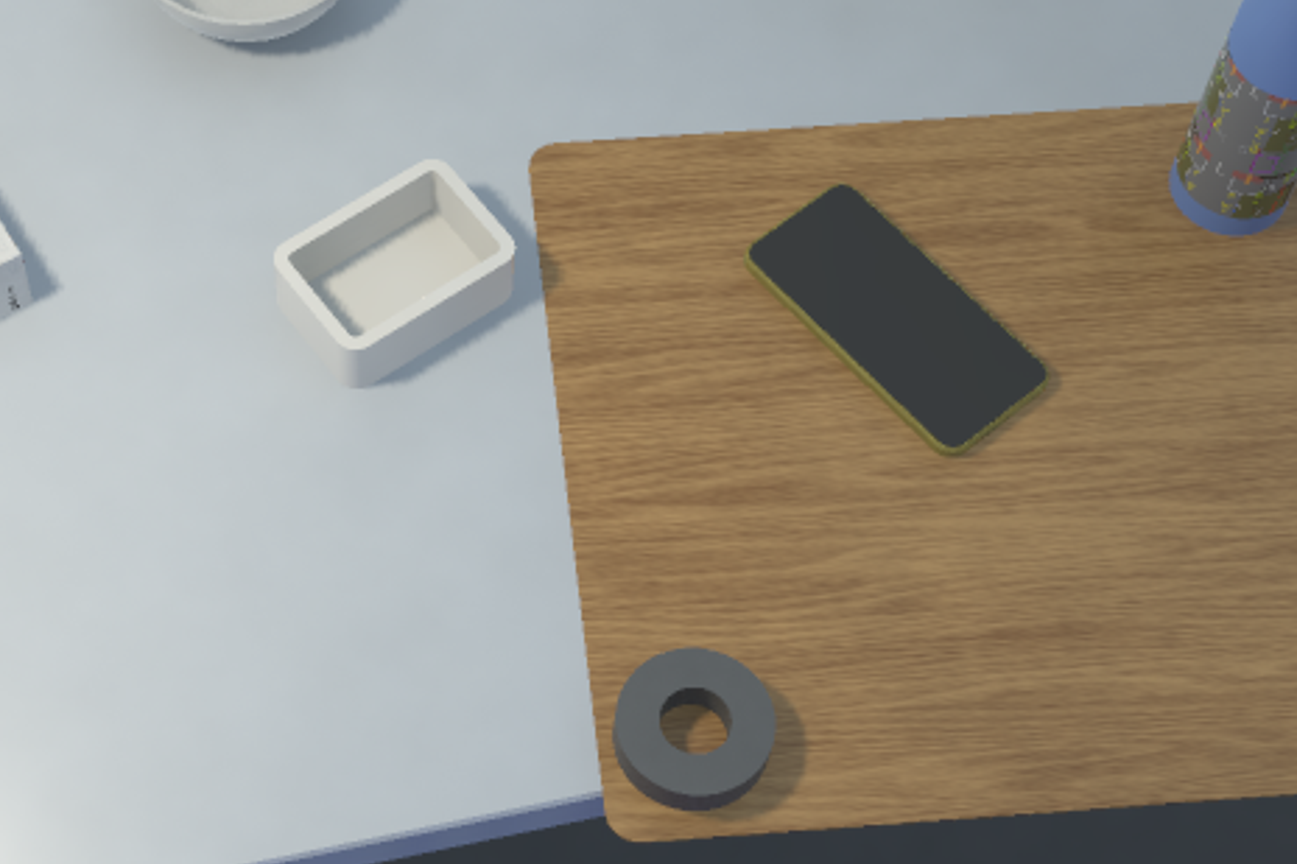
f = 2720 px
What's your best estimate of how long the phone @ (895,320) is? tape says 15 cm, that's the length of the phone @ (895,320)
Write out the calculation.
Actual span ≈ 15.0 cm (given)
So the length is 15.0 cm.
